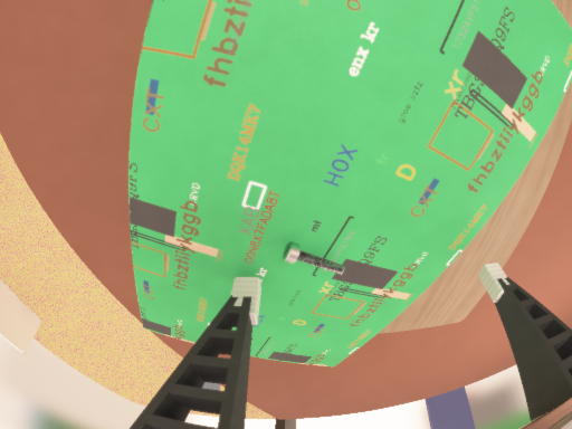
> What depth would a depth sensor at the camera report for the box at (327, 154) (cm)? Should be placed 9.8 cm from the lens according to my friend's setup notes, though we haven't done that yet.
Approximately 7.7 cm.
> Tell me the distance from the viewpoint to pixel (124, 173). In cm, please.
Close to 17.1 cm.
